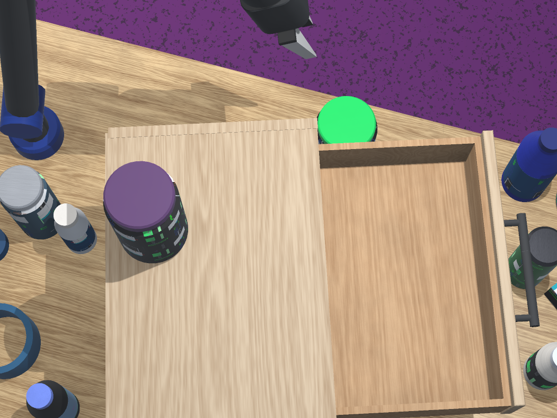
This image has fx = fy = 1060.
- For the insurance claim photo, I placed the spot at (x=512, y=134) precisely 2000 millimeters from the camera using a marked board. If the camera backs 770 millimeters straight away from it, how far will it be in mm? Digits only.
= 2770
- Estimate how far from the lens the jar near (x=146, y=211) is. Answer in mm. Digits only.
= 874
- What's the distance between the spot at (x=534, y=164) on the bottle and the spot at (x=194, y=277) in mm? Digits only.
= 416
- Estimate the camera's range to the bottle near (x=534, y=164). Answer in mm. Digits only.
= 1154
